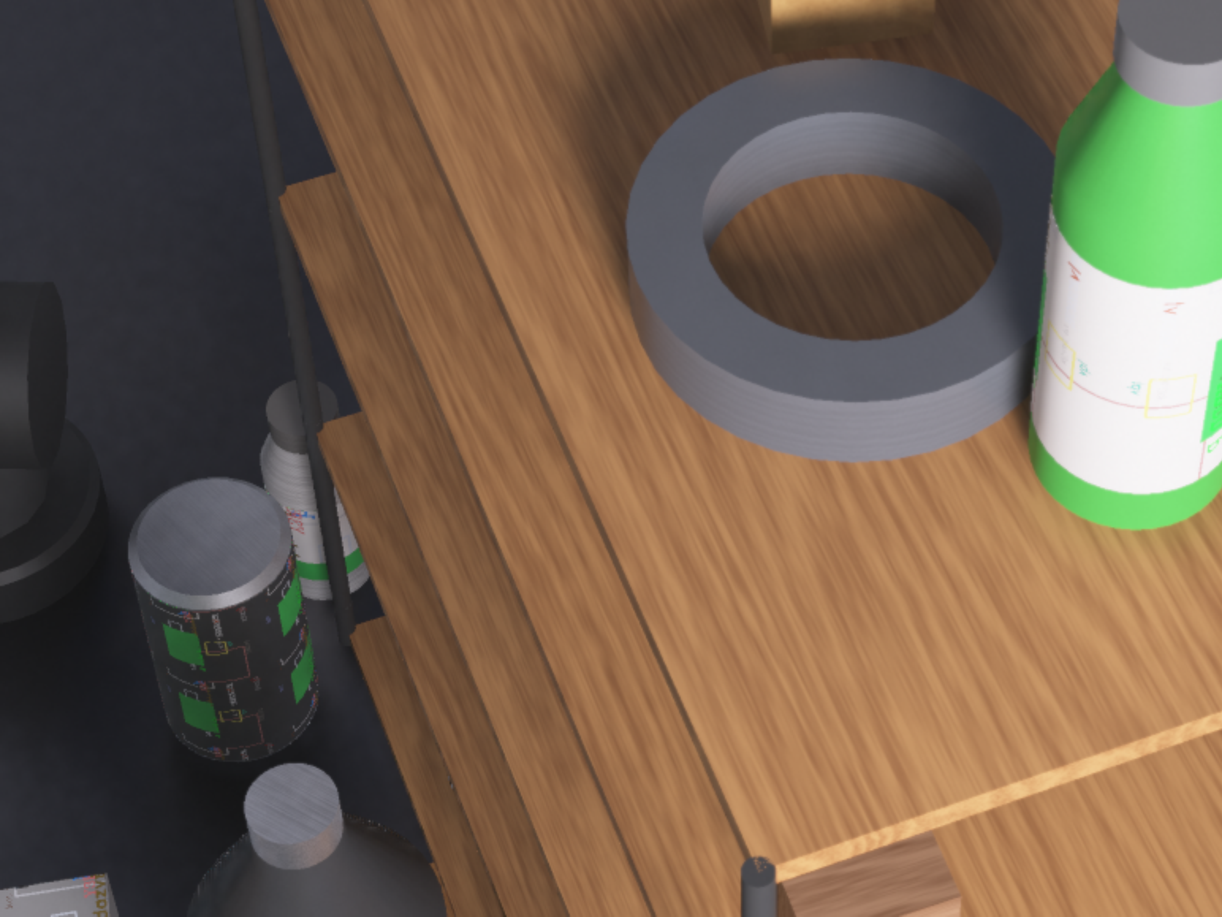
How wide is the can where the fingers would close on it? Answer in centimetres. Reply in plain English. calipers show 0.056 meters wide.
From what you told me, 5.6 centimeters.
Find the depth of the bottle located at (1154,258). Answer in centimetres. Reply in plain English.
68.2 centimeters.
